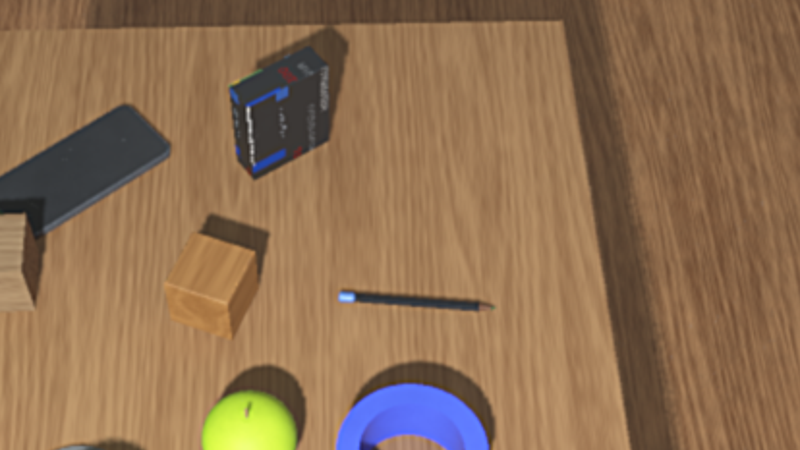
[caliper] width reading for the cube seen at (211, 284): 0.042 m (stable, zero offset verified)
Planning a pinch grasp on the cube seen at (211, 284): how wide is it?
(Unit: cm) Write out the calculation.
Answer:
Actual size = 4.2 cm (from the question)
Answer: 4.2 cm
